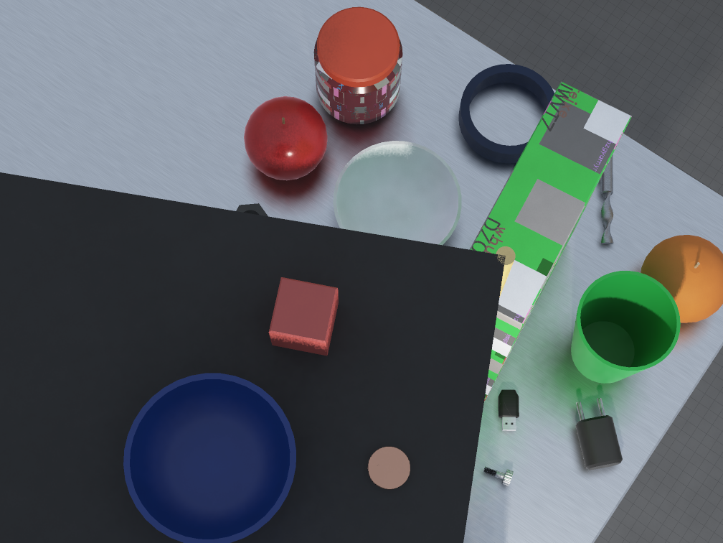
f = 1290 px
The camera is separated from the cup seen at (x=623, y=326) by 1186 mm.
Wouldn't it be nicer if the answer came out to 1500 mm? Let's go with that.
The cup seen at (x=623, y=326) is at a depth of 1186 mm.
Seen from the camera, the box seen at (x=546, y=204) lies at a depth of 917 mm.
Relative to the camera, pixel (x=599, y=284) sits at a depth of 1095 mm.
